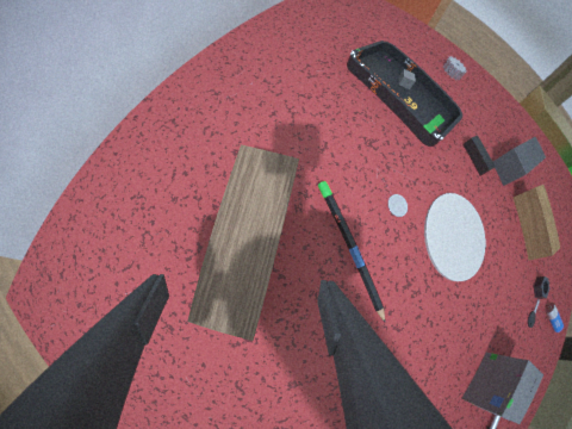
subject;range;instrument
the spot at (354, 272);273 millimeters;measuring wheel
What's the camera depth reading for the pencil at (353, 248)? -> Approx. 269 millimeters.
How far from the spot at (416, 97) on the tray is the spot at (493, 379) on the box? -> Approx. 453 millimeters.
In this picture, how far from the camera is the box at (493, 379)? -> Approx. 210 millimeters.
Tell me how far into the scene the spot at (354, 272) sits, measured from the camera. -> 273 millimeters.
